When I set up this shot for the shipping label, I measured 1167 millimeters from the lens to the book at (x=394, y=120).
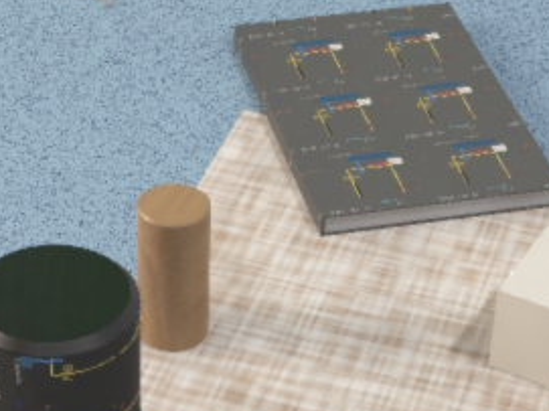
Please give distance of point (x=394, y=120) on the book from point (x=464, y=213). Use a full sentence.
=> The segment joining point (x=394, y=120) on the book and point (x=464, y=213) has a length of 79 millimeters.
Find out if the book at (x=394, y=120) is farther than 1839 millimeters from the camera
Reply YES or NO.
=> NO
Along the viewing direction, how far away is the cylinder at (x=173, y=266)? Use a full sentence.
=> The z-distance from the camera to the cylinder at (x=173, y=266) is 988 millimeters.
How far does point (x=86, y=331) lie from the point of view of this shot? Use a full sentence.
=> Along the camera's viewing axis, point (x=86, y=331) is 859 millimeters out.
